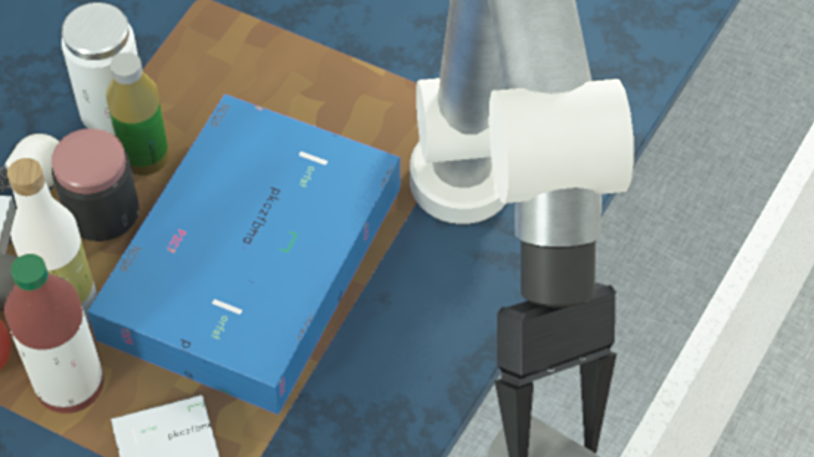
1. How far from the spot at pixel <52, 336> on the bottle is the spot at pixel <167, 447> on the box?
Looks like 0.16 meters.
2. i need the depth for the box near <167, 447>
Close to 1.46 meters.
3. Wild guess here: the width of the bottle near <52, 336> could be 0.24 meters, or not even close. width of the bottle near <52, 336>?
roughly 0.06 meters
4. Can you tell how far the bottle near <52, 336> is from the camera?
I'd say 1.38 meters.
